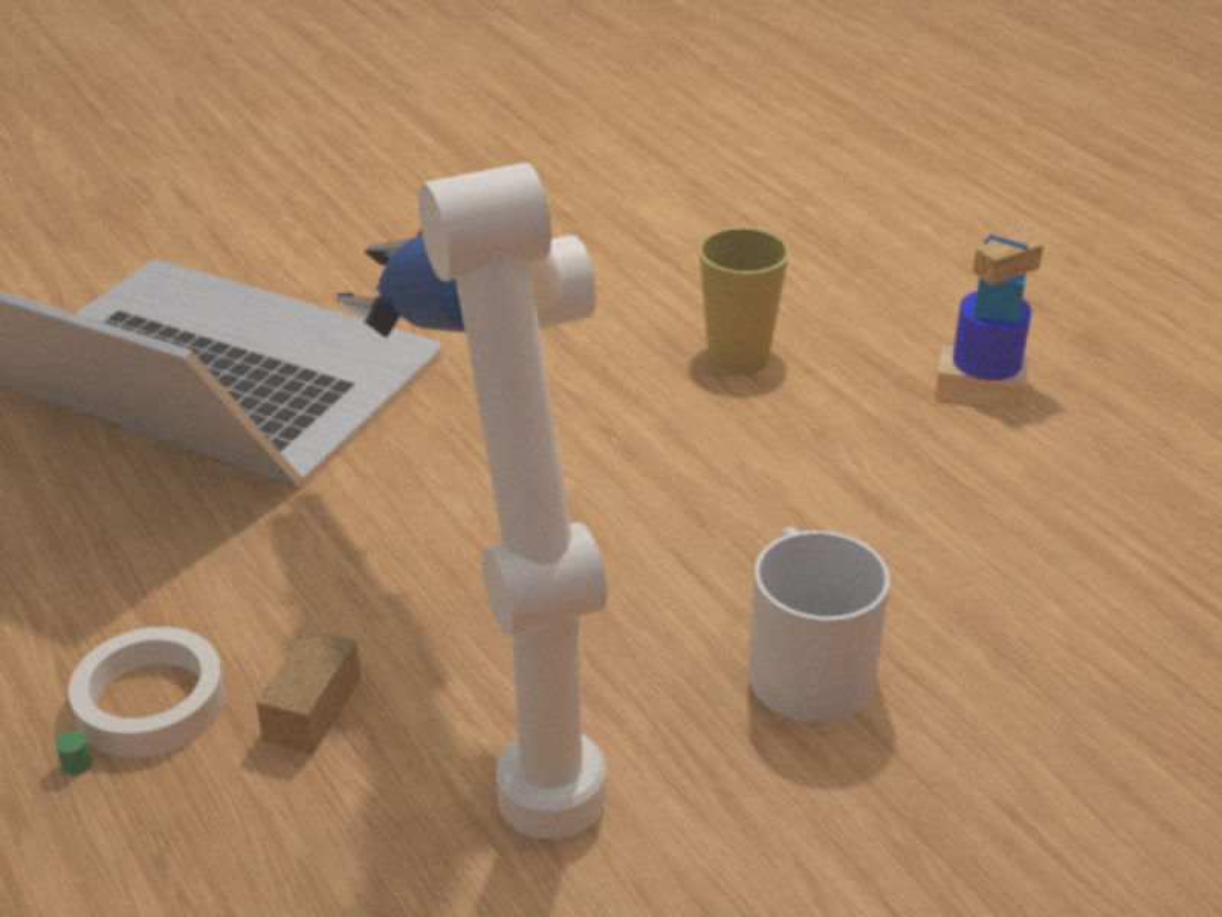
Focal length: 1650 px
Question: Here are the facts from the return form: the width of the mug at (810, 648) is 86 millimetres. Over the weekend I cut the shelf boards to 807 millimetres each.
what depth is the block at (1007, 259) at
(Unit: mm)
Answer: 1342

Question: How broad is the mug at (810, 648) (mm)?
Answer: 86

